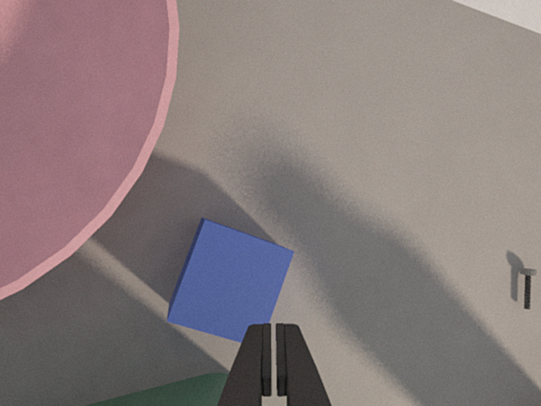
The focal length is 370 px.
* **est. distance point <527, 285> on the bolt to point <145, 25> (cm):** 21.5
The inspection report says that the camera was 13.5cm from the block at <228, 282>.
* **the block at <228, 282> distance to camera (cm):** 13.5
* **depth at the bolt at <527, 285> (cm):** 19.1
